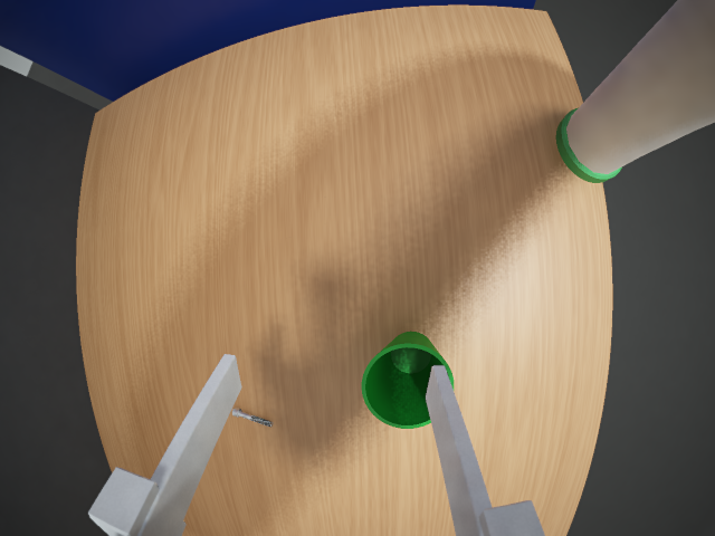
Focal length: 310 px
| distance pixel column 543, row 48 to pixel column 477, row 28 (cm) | 9.2 |
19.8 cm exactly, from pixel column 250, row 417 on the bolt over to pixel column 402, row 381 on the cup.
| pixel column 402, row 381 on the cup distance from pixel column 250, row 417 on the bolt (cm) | 19.8 |
